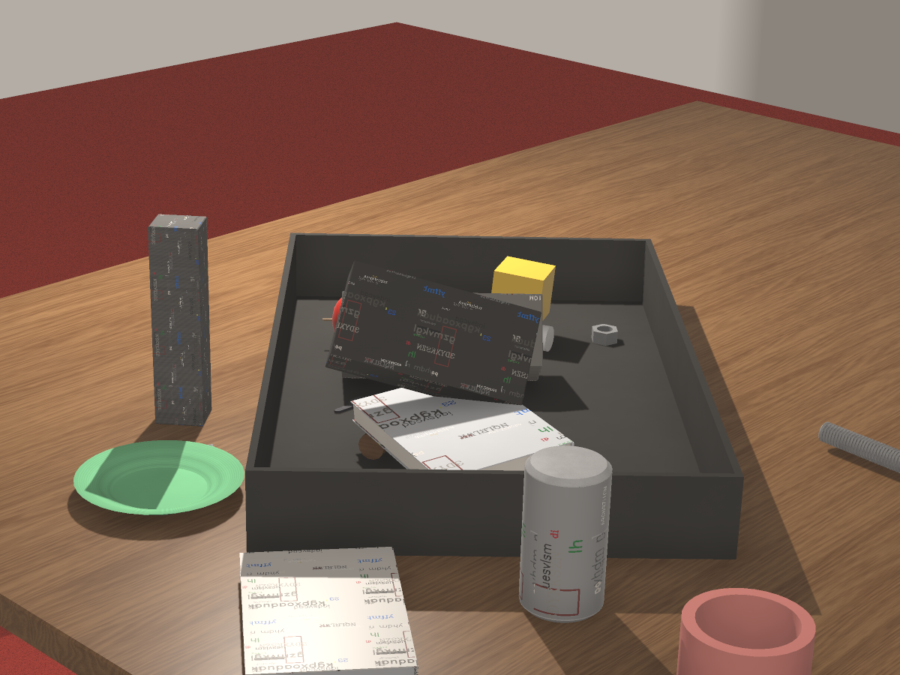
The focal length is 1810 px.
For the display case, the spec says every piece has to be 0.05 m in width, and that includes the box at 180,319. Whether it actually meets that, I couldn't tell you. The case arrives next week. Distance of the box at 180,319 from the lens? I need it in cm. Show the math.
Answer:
True span ≈ 5.2 cm
Endpoints: (151, 321), (208, 319)
Span in the image = sqrt((208 - 151)^2 + (321 - 319)^2) = 57 px
Distance from the camera = focal length * true span / span in the image = 1810 * 5.2 / 57 = 165.1 cm
